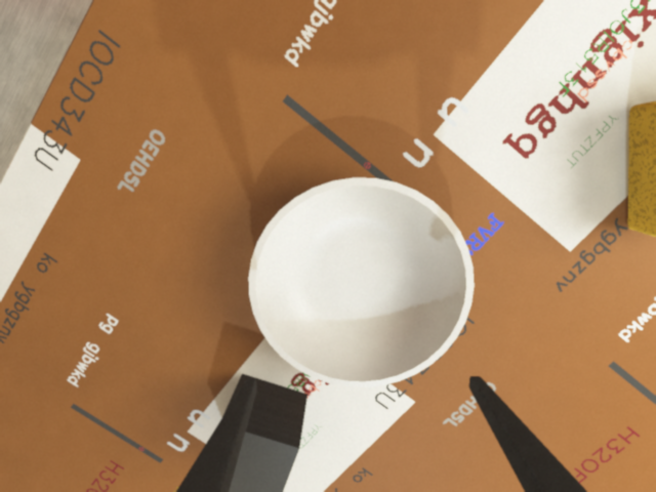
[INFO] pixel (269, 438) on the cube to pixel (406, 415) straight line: 8 cm.
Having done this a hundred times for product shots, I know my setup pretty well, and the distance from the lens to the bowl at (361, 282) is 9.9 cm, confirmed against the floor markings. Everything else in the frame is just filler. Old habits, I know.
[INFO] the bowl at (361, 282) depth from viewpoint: 9.9 cm.
